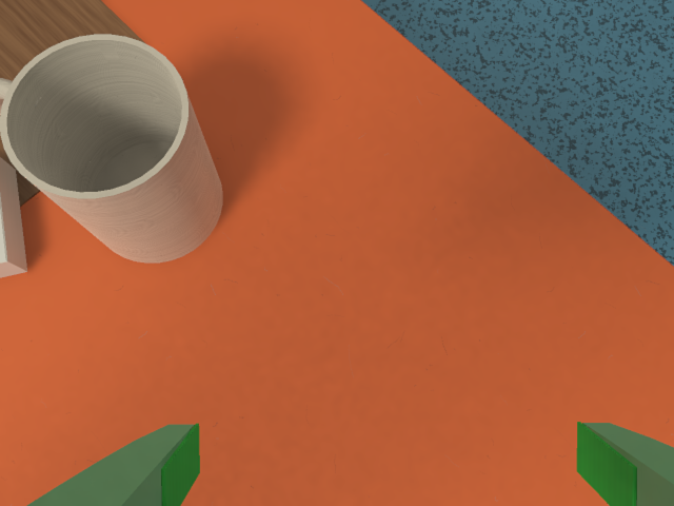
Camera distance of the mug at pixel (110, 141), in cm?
34 centimetres
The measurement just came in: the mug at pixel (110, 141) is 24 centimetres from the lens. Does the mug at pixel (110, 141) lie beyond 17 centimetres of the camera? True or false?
True
